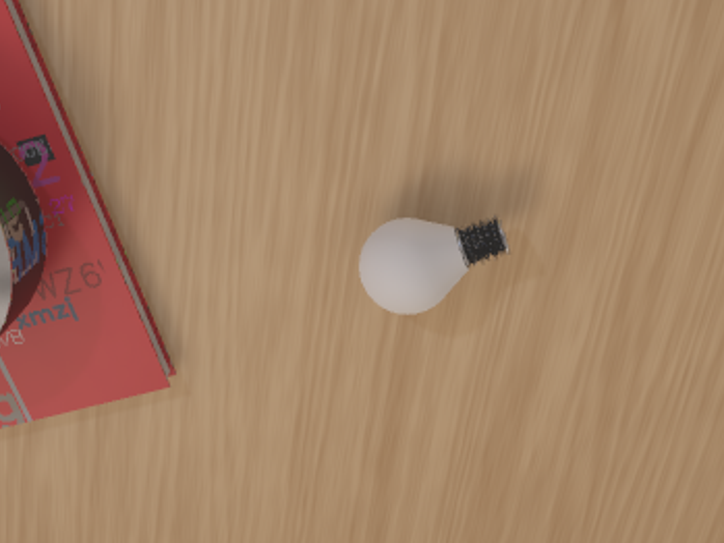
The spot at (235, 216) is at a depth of 29.5 centimetres.
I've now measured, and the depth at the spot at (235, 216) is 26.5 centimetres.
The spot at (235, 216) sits 26.5 centimetres from the camera.
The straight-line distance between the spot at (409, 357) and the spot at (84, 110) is 11.9 centimetres.
